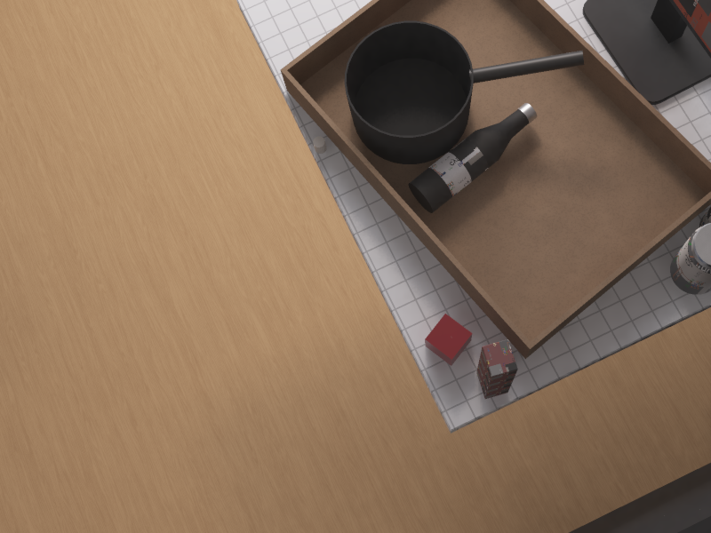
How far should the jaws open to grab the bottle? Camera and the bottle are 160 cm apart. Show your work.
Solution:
Distance = 160.0 cm (given)
Edge pixels: (464, 140), (486, 169)
Size in pixels = √((486 - 464)² + (169 - 140)²) = 36 px
Focal length ≈ 990 px
Physical size = distance × size in pixels / focal length = 160.0 × 36 / 990 = 5.8 cm
